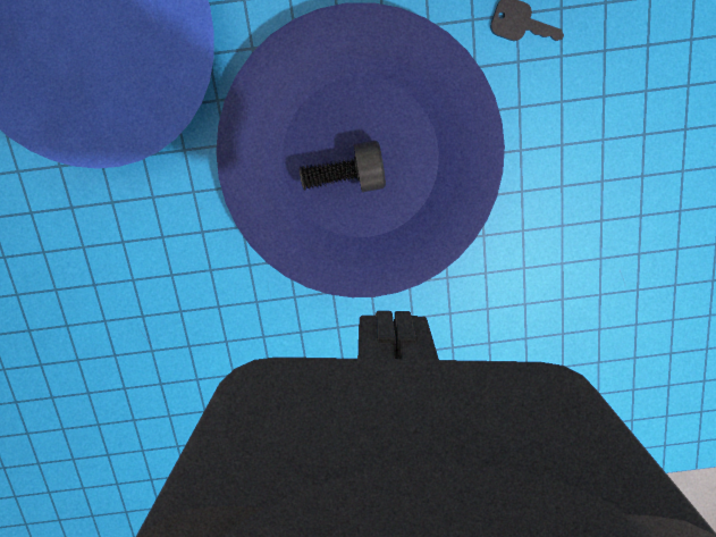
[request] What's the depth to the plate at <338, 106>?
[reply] Looks like 31.2 cm.
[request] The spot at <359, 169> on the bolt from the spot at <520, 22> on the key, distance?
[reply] Estimated: 13.6 cm.
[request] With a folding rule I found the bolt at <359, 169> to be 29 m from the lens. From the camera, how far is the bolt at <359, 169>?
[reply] It looks closer to 29.4 cm, so I'd double-check that 29 m.
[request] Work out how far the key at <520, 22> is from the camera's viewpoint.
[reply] Close to 30.1 cm.
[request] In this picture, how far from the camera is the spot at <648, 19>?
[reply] Maybe 30.6 cm.
